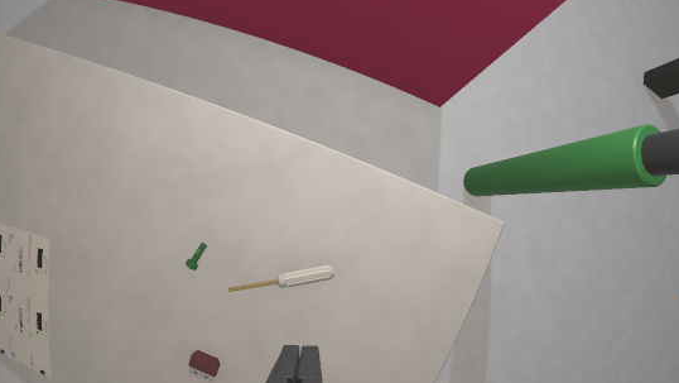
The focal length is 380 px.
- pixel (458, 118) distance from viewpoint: 1110 mm
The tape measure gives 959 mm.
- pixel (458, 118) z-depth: 959 mm
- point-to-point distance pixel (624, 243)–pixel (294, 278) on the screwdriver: 1156 mm
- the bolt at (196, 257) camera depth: 335 mm
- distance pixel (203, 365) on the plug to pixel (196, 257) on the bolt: 112 mm
